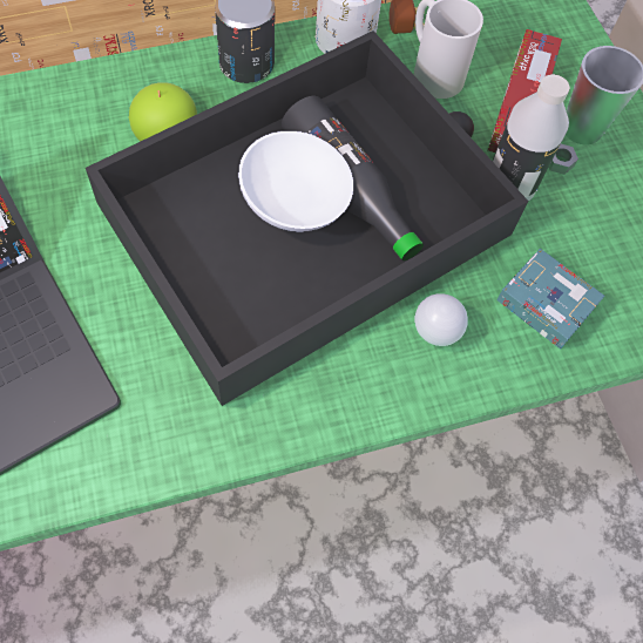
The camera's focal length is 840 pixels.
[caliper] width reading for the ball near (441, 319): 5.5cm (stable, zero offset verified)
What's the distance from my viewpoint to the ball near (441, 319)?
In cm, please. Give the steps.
Actual size = 5.5 cm (given)
Edges: (422, 301), (459, 337)
Size in pixels = √((459 - 422)² + (337 - 301)²) = 52 px
Depth = focal length · actual size / size in pixels = 840 · 5.5 / 52 = 88.8 cm
